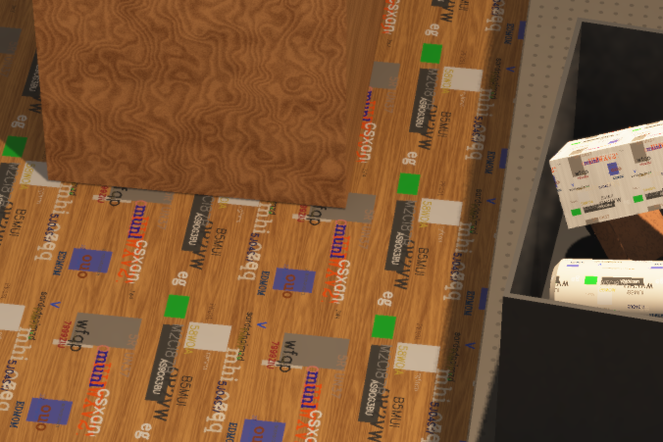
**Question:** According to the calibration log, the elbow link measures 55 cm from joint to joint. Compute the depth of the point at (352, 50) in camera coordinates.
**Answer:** Approx. 406 cm.

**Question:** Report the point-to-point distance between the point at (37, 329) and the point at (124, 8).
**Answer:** Approx. 43 cm.

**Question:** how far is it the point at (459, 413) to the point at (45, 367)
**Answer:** Approx. 53 cm.

